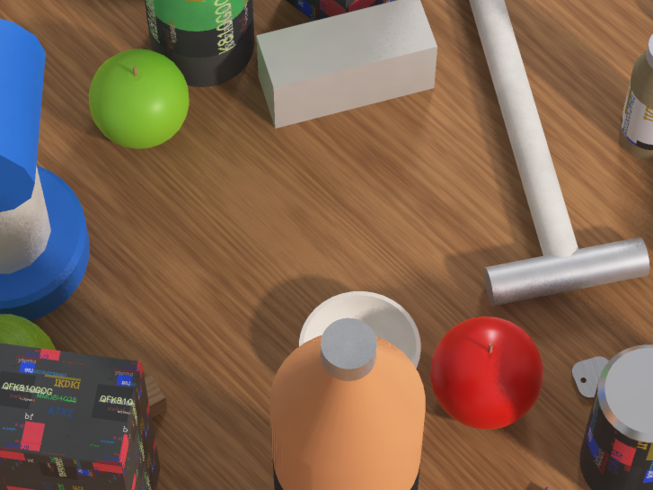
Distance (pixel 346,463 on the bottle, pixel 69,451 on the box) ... 0.2 m
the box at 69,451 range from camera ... 1.3 m
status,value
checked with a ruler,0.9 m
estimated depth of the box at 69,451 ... 0.9 m
